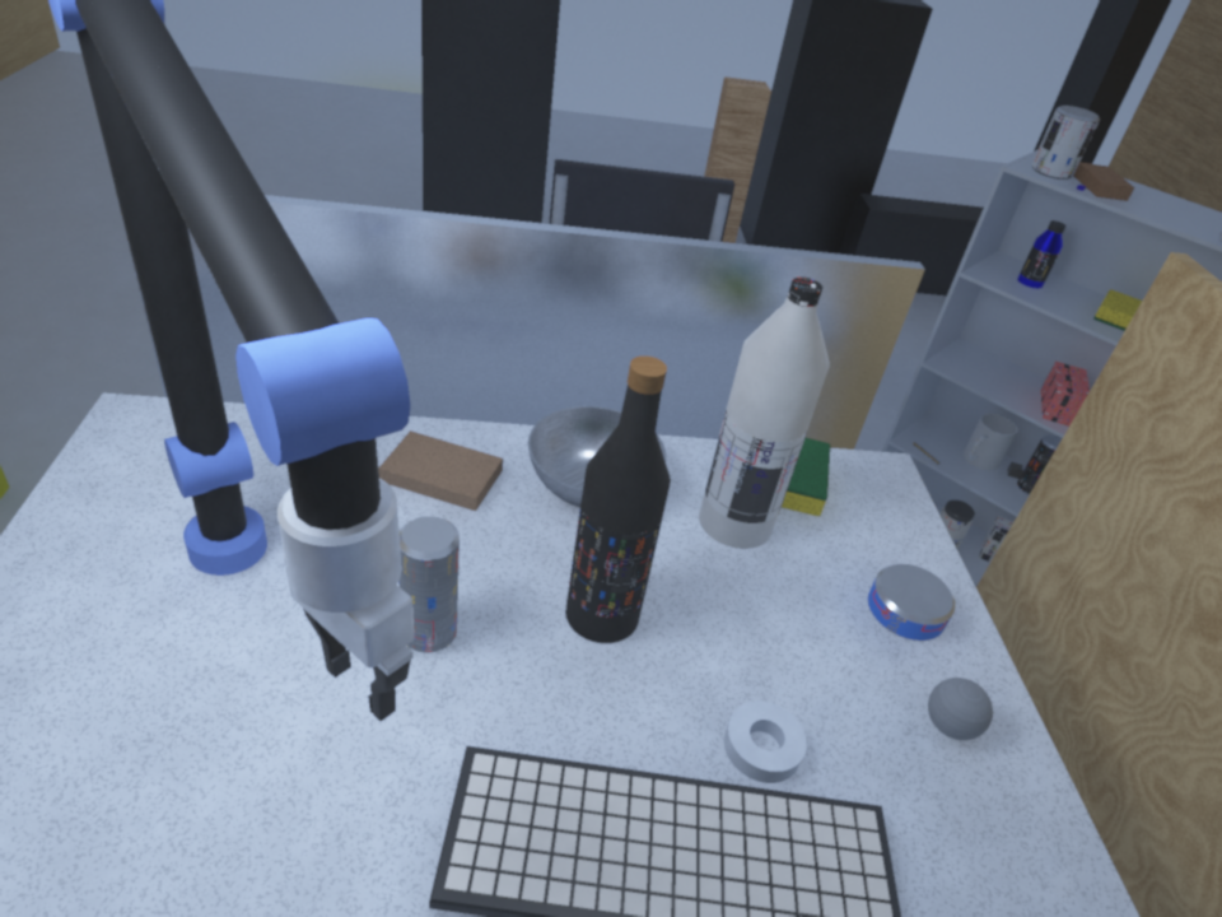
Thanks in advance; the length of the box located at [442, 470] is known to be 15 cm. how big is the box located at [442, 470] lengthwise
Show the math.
Actual span ≈ 15.0 cm (your figure)
No estimate is needed, so the answer is 15.0 cm.
